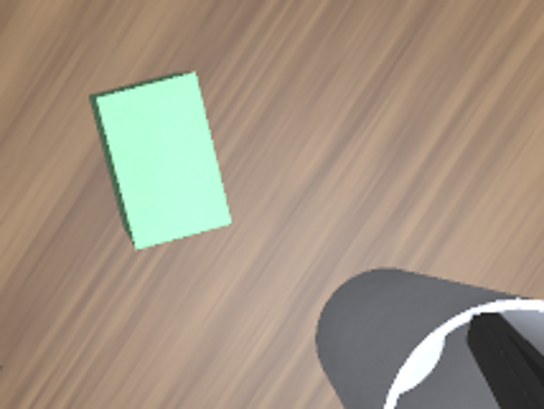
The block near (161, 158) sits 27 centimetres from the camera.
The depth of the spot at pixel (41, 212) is 30 centimetres.
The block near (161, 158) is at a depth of 27 centimetres.
